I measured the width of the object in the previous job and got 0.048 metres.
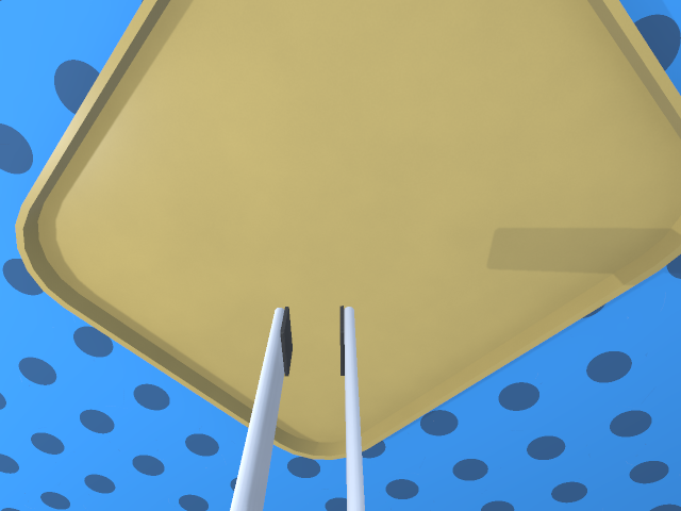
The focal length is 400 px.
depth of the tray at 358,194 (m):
0.2
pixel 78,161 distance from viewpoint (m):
0.2
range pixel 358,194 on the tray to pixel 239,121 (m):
0.06
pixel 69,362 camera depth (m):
0.26
